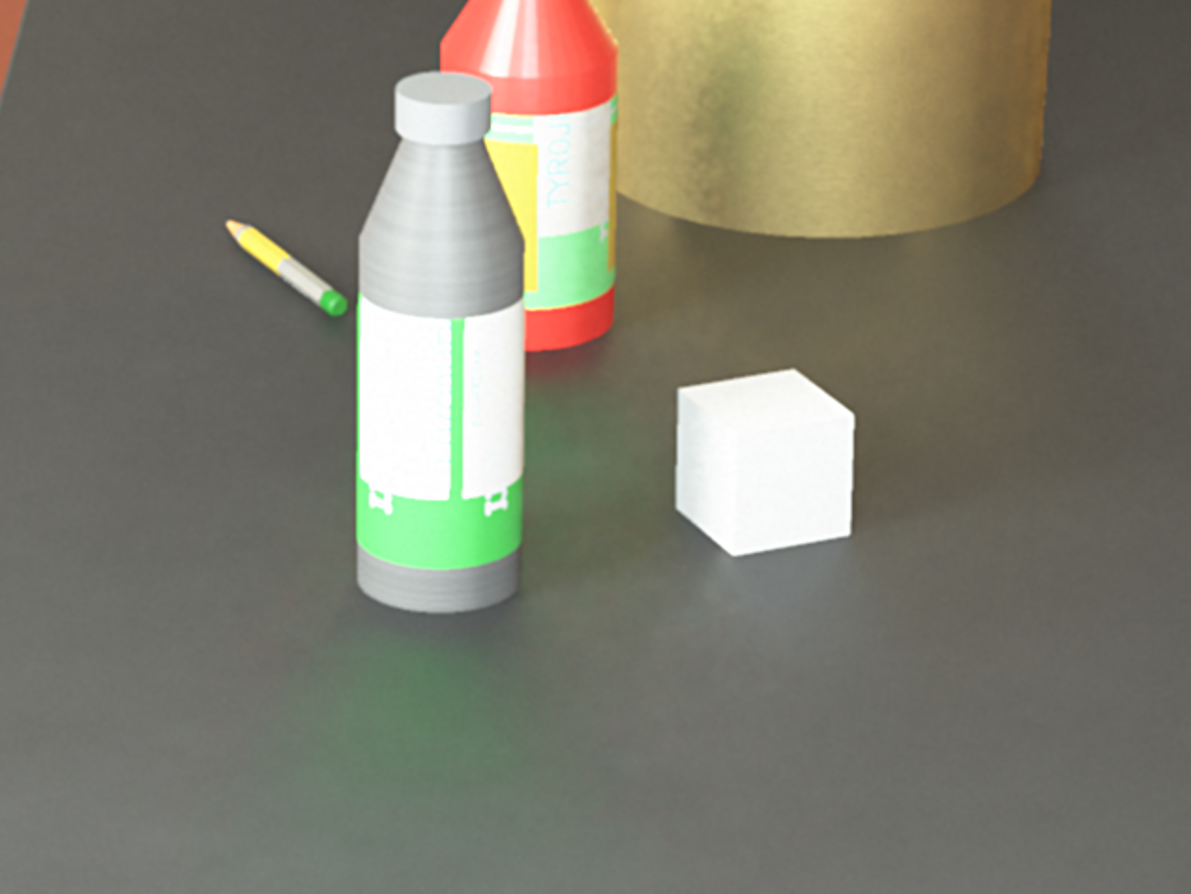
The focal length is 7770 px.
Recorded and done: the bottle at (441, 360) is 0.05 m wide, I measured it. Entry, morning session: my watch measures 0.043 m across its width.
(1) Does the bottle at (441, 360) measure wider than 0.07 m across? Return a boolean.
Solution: False
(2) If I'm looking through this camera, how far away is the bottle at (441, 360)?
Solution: 2.38 m
